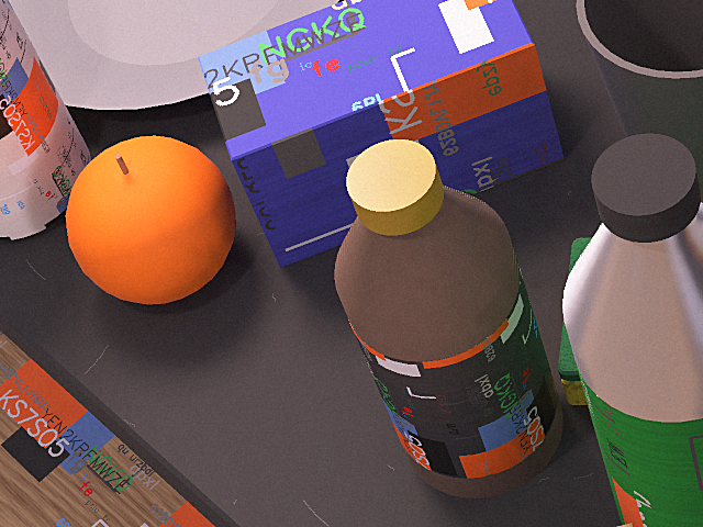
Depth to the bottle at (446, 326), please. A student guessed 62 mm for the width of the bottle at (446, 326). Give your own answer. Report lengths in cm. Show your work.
Physical size ≈ 6.1 cm
Endpoints: (361, 350), (524, 284)
Size in pixels = sqrt((524 - 361)^2 + (350 - 284)^2) = 176 px
Focal length ≈ 2090 px
Distance from the camera = focal length * physical size / size in pixels = 2090 * 6.1 / 176 = 72.4 cm
